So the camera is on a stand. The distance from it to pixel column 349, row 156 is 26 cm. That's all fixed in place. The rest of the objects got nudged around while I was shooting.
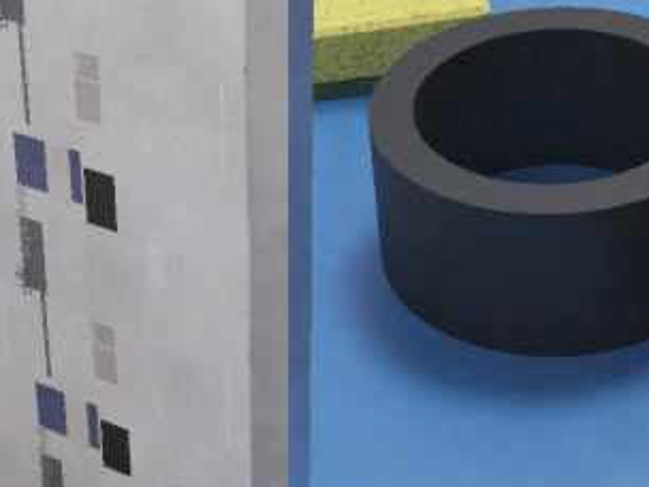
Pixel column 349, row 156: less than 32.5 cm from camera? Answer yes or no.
Yes
